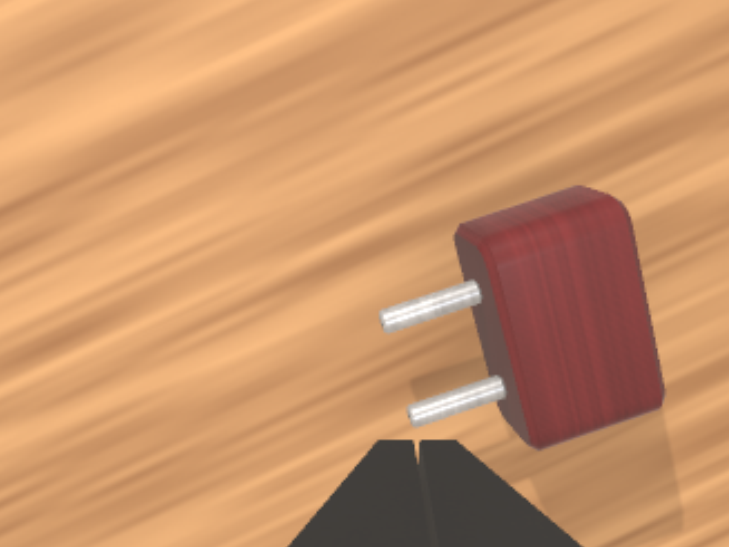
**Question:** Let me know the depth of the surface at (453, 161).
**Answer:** 6.4 inches

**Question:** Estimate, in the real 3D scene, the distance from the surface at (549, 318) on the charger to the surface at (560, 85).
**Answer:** 1.7 inches

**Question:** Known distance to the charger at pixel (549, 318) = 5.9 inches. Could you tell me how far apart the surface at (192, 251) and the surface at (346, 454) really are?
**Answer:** 2 inches

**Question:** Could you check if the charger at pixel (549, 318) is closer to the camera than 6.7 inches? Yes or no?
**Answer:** yes

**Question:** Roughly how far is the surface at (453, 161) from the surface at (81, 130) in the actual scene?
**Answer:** 2.6 inches

